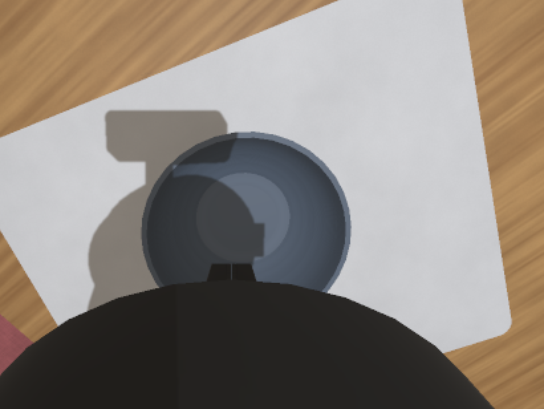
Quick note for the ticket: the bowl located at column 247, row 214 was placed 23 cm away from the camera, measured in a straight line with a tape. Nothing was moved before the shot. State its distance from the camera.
23 cm.
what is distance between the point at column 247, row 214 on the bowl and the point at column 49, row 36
16 cm.
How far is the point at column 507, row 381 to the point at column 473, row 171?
18 cm.
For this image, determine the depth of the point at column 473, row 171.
25 cm.
